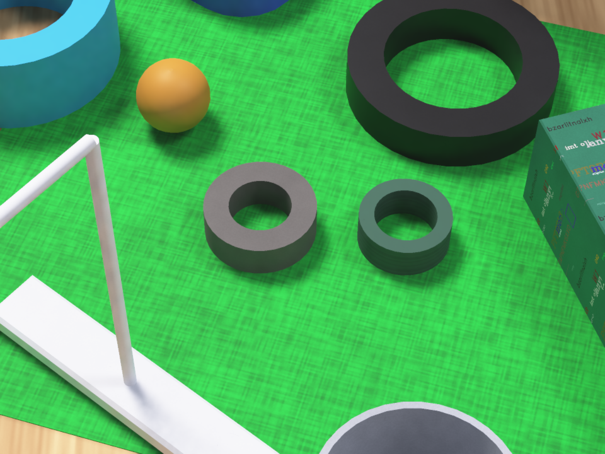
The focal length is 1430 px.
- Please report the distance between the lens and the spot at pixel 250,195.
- Depth: 740mm.
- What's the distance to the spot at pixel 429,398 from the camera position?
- About 676mm from the camera.
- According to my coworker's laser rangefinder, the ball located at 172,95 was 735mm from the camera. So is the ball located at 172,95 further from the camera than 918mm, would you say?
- No
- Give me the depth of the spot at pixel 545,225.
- 718mm from the camera.
